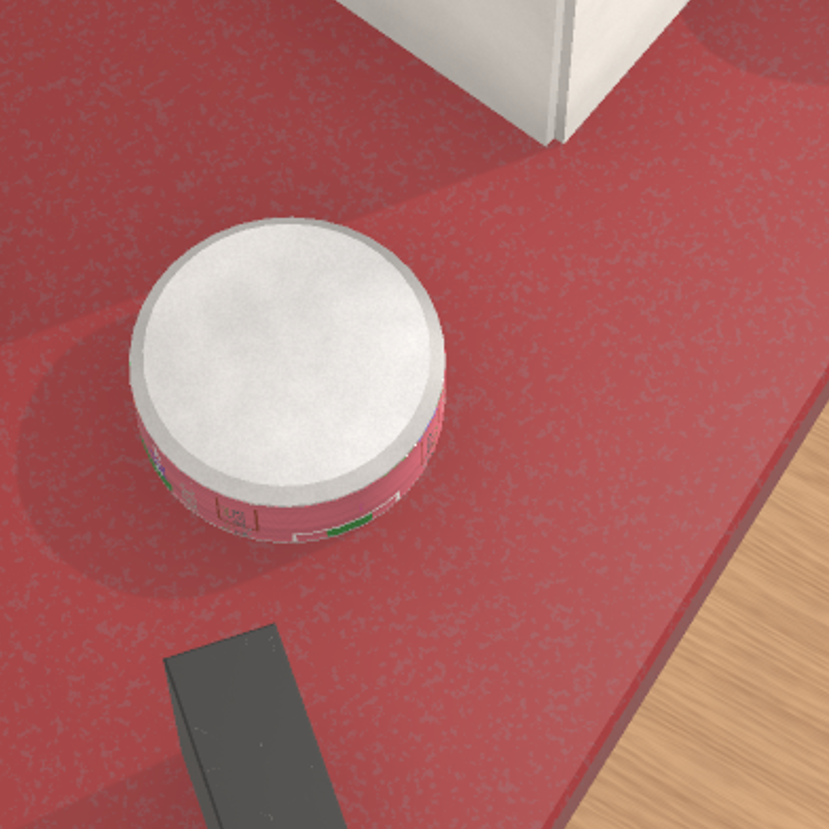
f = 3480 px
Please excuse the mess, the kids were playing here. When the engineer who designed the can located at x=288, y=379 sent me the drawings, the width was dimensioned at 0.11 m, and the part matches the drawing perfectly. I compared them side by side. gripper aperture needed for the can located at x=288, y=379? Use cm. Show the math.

Actual span = 11.0 cm (from the question)
No estimate is needed, so the answer is 11.0 cm.
